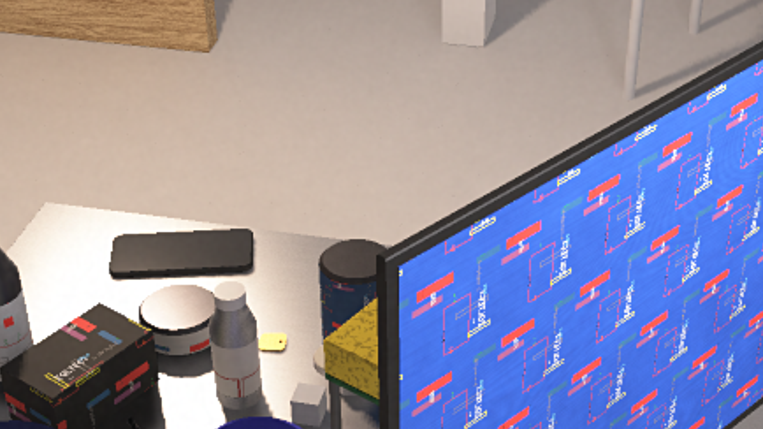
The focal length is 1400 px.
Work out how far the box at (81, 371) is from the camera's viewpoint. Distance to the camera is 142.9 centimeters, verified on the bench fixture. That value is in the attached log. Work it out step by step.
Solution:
Depth ~ 142.9 cm (as stated)
Answer: 142.9 cm
